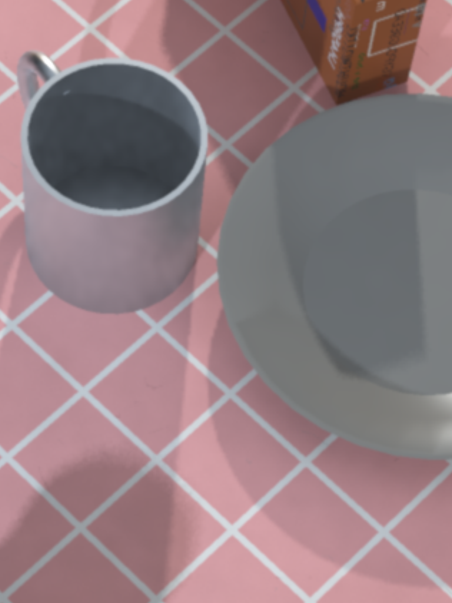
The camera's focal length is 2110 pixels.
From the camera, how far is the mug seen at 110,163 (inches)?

41.3

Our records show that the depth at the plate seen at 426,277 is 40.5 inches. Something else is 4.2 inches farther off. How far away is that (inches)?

44.7

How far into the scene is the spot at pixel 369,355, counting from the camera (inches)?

39.6

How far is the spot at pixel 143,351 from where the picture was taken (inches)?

39.5

